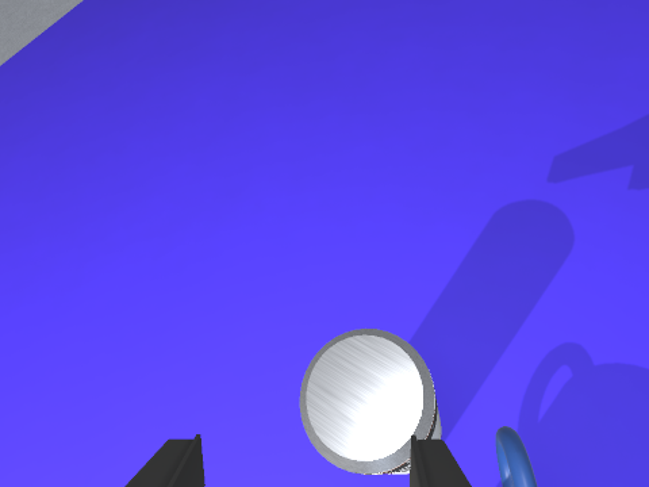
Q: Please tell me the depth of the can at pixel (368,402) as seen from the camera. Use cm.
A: 14.9 cm.
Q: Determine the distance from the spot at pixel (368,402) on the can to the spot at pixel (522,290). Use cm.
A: 18.8 cm.
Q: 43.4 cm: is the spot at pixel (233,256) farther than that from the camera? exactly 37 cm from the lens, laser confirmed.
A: No.
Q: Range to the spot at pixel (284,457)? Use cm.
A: 27.3 cm.
